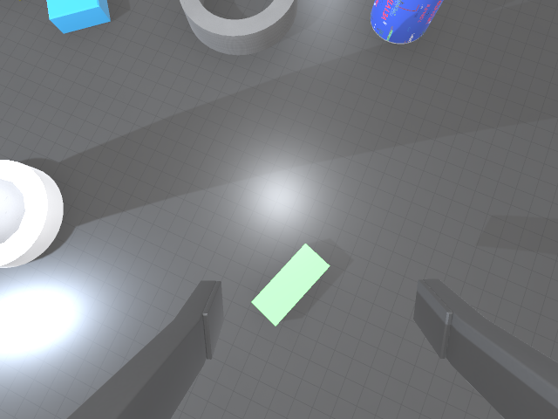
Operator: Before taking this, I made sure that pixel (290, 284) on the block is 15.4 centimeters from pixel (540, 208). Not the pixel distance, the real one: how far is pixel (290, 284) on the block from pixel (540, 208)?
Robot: 15.4 centimeters
